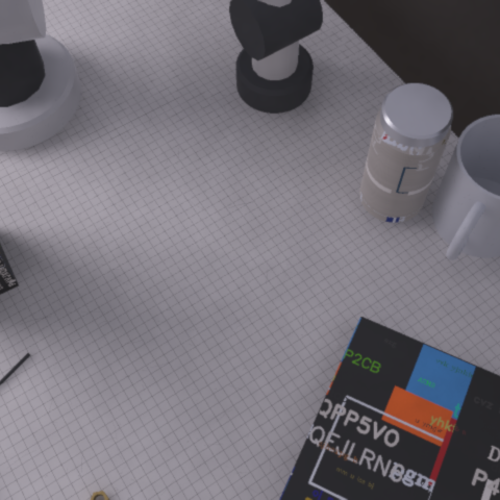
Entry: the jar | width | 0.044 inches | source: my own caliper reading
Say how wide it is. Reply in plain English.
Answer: It looks closer to 2.2 inches, so I'd double-check that 0.044 inches.
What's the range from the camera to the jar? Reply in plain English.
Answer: I'd estimate 22.2 inches.
